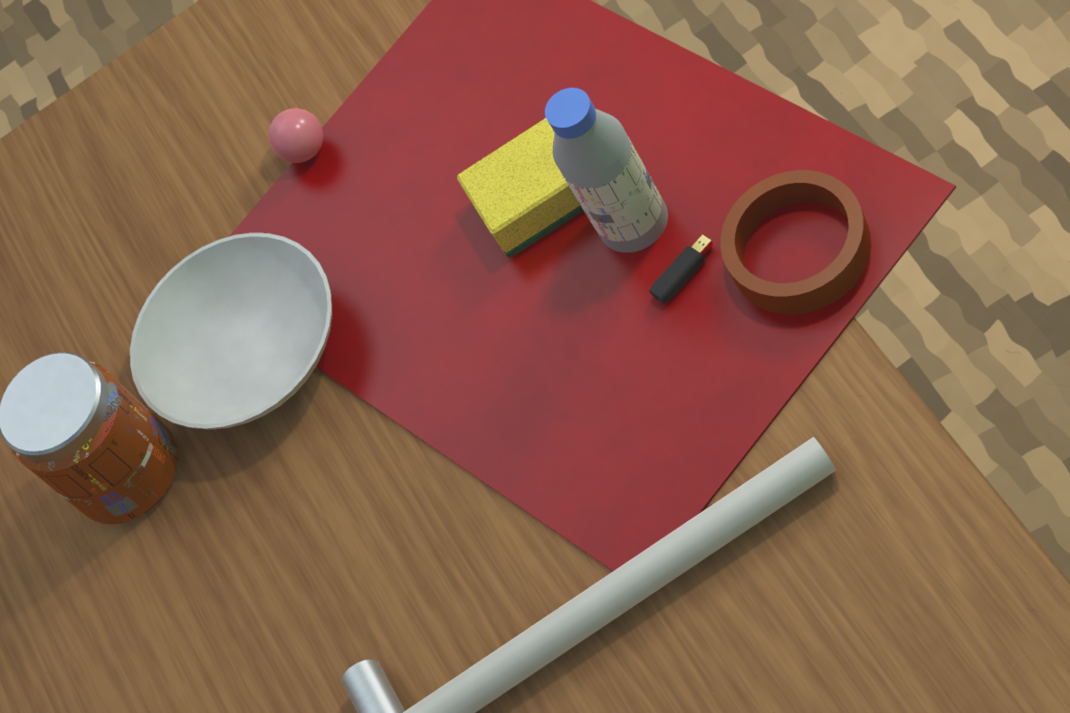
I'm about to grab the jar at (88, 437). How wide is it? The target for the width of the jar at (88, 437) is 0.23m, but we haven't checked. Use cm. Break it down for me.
Distance from the camera ~ 152.0 cm
Endpoints: (48, 484), (127, 390)
Size in pixels = sqrt((127 - 48)**2 + (484 - 390)**2) = 123 px
Focal length ~ 2280 px
True size = distance from the camera * size in pixels / focal length = 152.0 * 123 / 2280 = 8.2 cm
